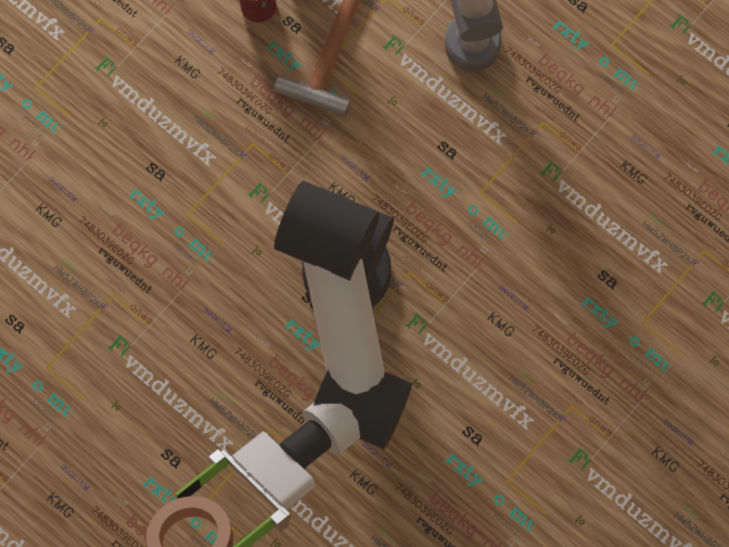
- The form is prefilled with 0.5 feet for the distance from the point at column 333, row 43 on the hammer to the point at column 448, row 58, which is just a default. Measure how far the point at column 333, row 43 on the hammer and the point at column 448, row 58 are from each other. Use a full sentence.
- The 3D distance between the point at column 333, row 43 on the hammer and the point at column 448, row 58 comes to 0.6 feet.
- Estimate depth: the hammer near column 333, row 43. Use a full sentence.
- In camera coordinates, the hammer near column 333, row 43 has a depth of 11 feet.
